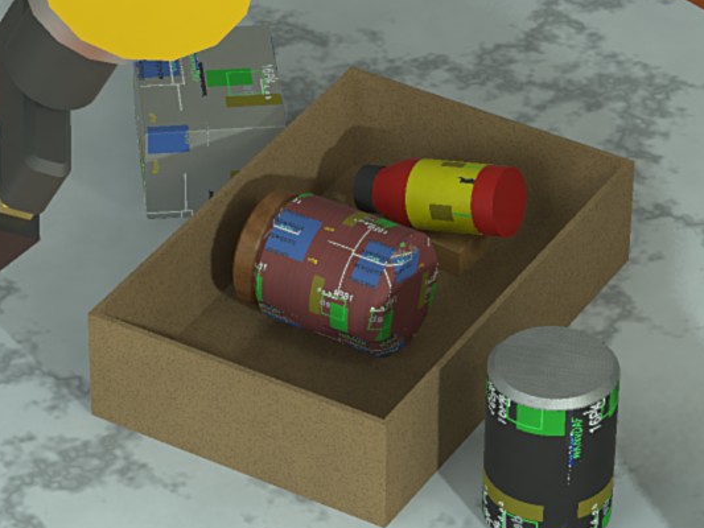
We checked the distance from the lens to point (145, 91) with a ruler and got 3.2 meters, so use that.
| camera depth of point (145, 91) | 3.2 meters |
